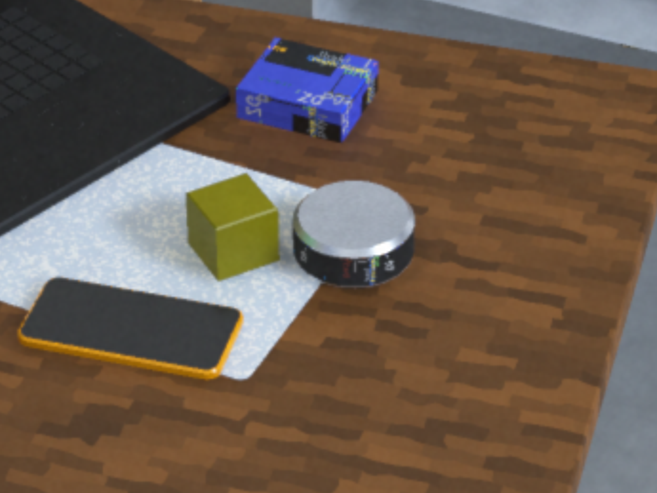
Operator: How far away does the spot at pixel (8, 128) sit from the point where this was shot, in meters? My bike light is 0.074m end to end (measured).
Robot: 1.81m
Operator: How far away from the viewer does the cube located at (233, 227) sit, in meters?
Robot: 1.66m
